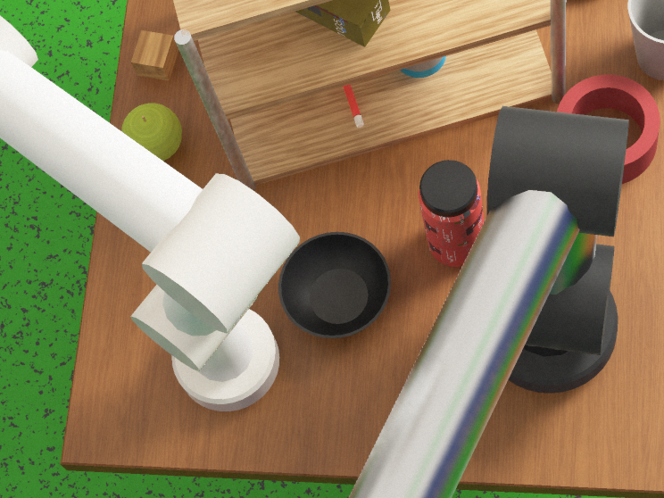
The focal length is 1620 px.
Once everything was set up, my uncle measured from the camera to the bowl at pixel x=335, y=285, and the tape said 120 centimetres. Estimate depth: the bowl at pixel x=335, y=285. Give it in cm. 120 cm
